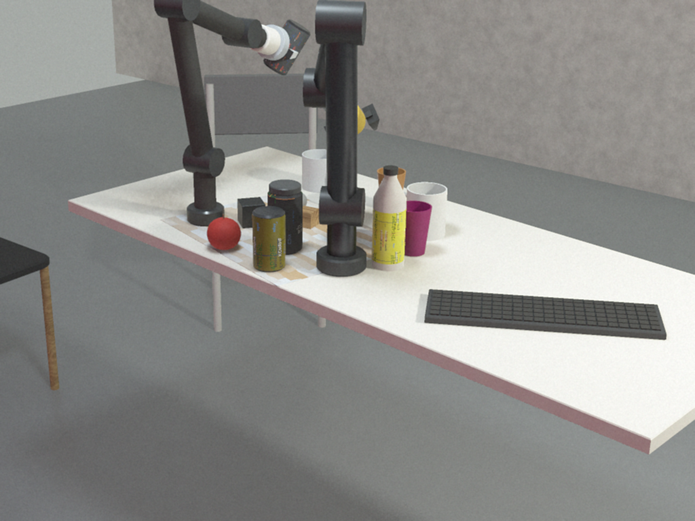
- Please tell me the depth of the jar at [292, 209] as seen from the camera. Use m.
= 2.32
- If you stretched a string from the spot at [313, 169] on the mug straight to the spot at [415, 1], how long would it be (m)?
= 3.67
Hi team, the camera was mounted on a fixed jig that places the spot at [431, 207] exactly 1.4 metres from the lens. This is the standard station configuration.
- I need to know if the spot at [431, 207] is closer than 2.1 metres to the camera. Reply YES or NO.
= YES
